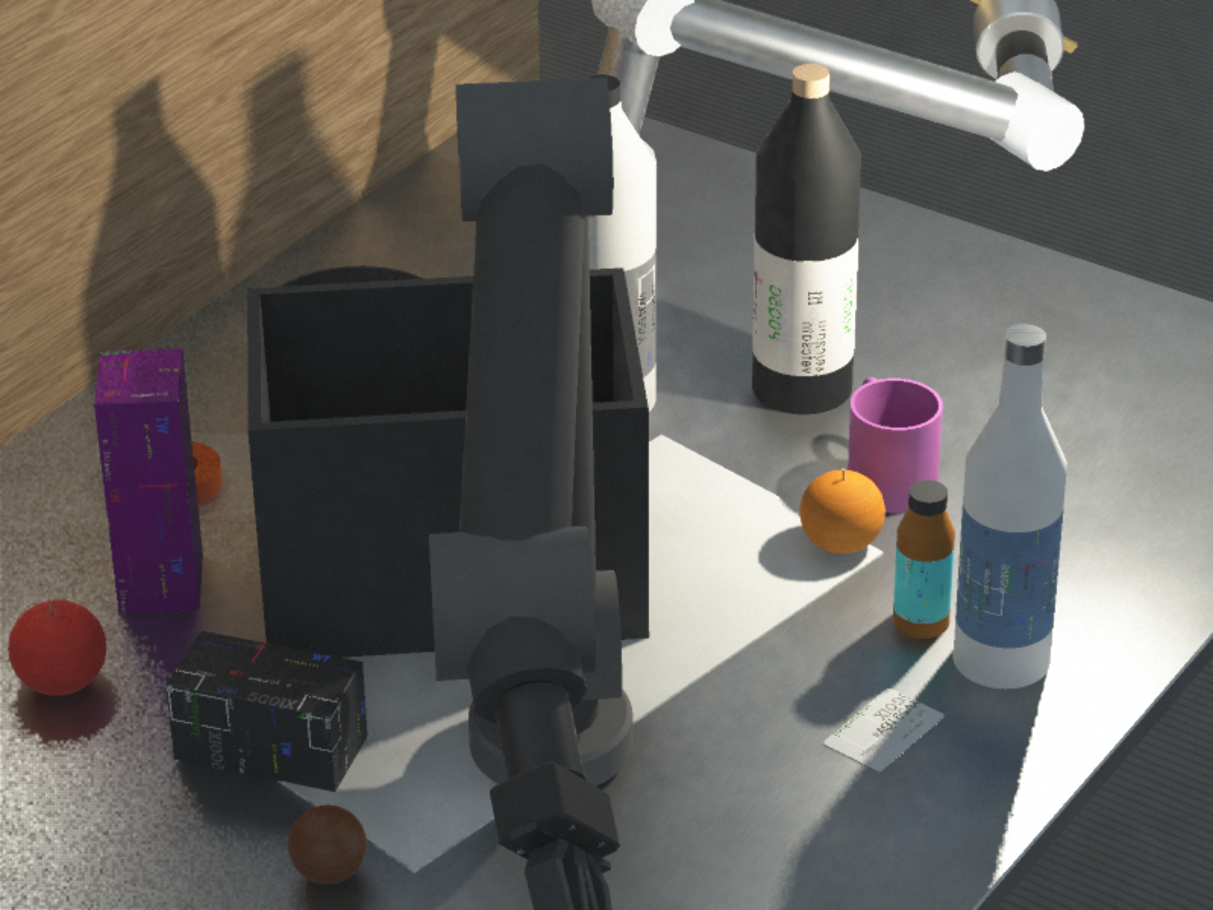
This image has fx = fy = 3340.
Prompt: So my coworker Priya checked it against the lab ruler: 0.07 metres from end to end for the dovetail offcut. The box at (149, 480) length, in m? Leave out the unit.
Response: 0.21

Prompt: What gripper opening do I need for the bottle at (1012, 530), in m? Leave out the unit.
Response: 0.07

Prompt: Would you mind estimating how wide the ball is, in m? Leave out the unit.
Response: 0.05

